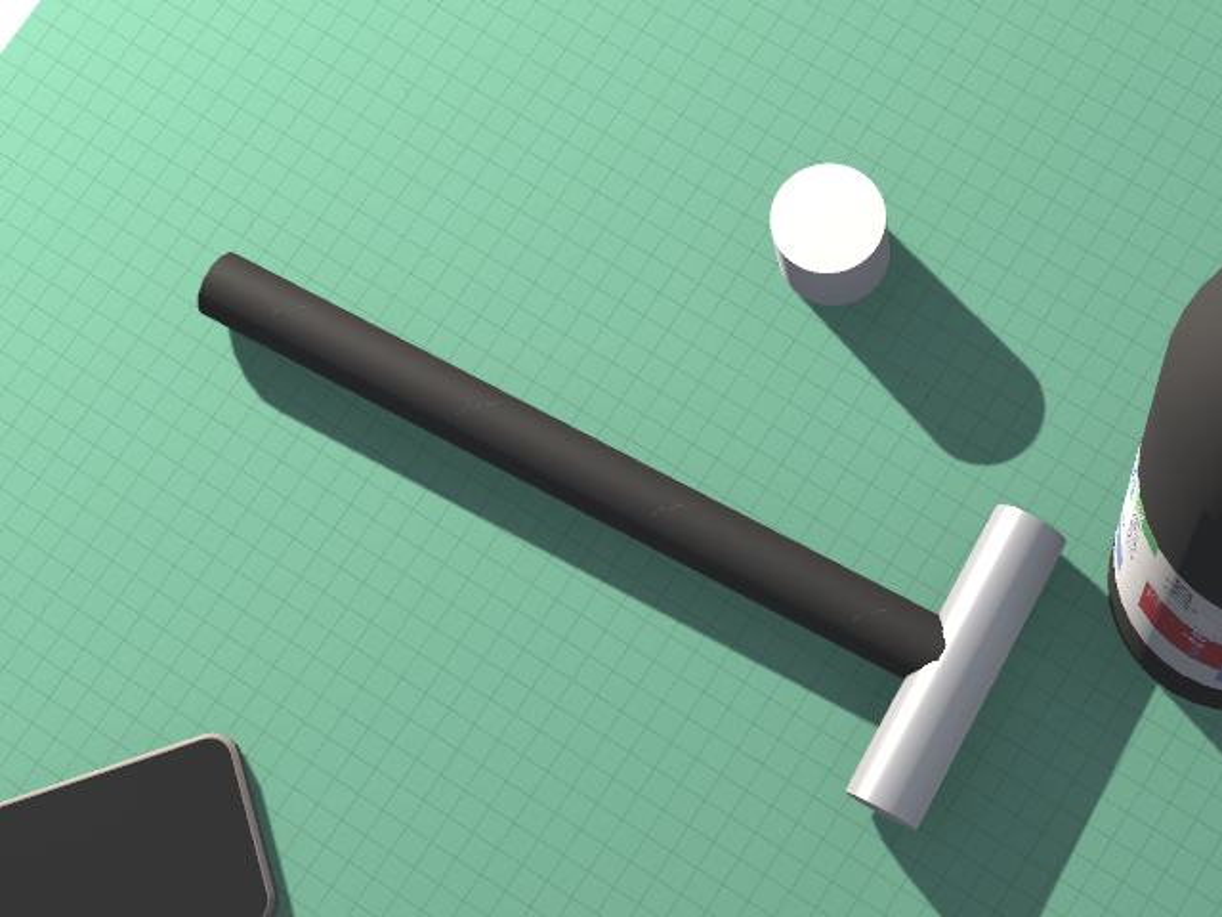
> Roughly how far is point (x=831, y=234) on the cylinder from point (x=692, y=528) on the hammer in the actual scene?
11.2cm
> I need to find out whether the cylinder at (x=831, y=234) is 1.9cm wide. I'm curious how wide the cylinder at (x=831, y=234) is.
3.9cm
